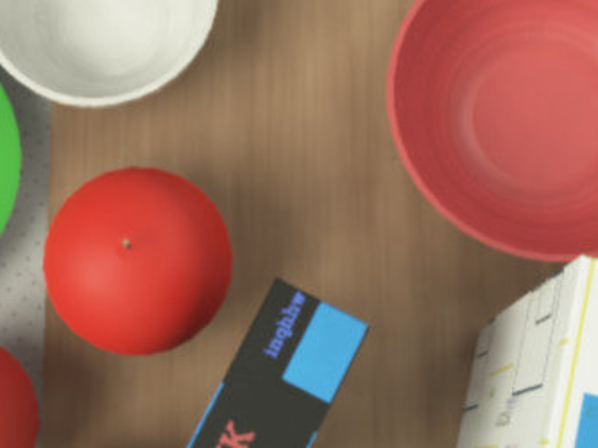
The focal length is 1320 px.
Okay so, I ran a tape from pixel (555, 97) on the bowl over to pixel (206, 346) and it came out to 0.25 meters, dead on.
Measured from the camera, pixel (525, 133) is 0.773 meters away.
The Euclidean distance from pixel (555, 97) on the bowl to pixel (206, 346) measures 0.25 meters.
